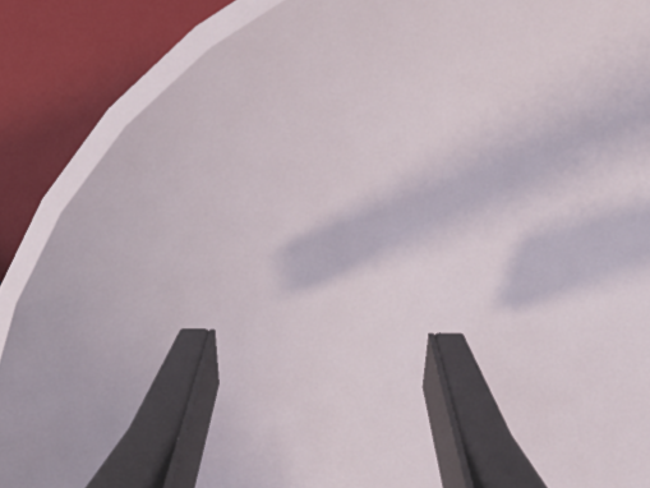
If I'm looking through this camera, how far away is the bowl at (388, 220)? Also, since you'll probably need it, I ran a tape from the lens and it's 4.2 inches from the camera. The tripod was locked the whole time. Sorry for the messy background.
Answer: 4.2 inches
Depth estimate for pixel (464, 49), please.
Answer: roughly 3.4 inches
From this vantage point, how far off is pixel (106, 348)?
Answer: roughly 3.9 inches
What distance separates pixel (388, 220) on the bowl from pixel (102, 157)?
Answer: roughly 1.9 inches
